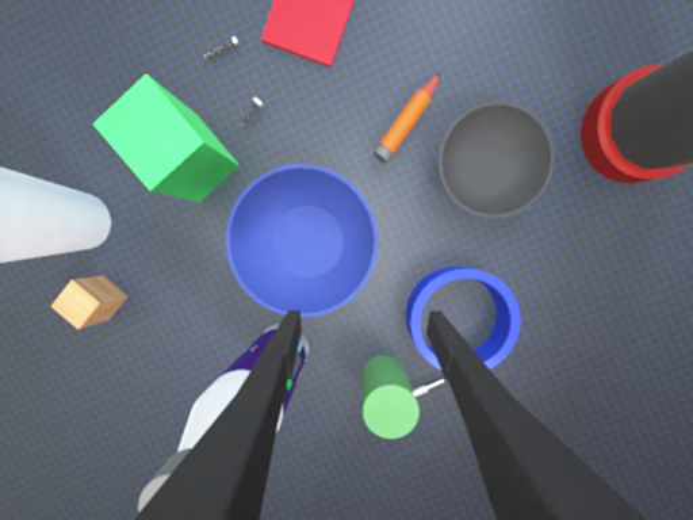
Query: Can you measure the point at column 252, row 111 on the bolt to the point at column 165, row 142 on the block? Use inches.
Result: ~3.2 inches.
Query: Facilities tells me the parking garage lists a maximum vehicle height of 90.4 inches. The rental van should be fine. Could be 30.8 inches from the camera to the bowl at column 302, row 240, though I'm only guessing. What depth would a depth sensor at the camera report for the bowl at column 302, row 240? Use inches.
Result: ~9.8 inches.
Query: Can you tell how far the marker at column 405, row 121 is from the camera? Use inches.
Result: ~9 inches.
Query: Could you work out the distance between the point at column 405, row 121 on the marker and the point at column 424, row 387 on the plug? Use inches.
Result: ~9.3 inches.
